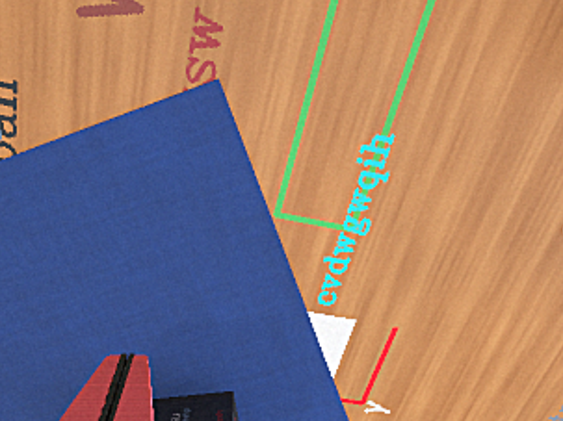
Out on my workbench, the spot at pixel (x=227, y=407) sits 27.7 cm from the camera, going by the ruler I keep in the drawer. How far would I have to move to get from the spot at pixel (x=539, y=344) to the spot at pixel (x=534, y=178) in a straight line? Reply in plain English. As the crow flies, the spot at pixel (x=539, y=344) to the spot at pixel (x=534, y=178) is 9.7 cm.
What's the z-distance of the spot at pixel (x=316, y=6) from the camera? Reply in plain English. The camera is separated from the spot at pixel (x=316, y=6) by 21 cm.
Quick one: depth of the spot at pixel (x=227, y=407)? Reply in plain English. The scene depth at the spot at pixel (x=227, y=407) is 27.7 cm.
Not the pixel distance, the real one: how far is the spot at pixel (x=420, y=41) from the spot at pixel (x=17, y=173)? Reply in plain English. The vector from the spot at pixel (x=420, y=41) to the spot at pixel (x=17, y=173) has a length of 17.4 cm.
